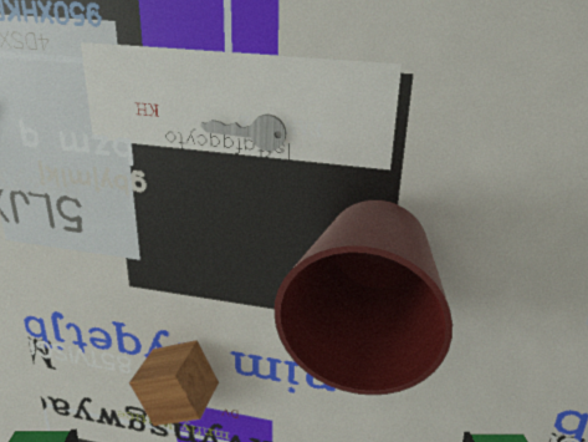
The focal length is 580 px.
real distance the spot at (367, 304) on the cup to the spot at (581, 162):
5.1 in
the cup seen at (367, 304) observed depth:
12.5 in
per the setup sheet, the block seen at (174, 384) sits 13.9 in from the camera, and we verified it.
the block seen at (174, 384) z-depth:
13.9 in
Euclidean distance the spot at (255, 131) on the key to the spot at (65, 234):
6 in
